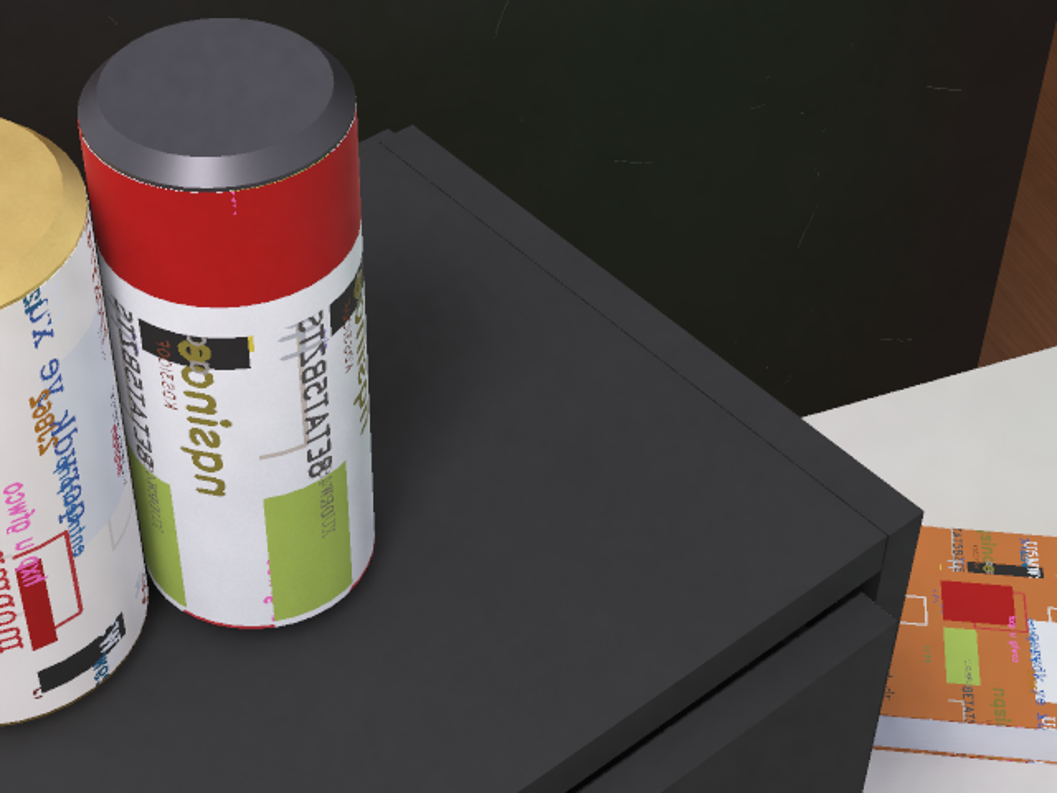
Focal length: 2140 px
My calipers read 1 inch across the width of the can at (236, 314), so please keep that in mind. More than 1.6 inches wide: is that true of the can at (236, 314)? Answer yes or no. No.
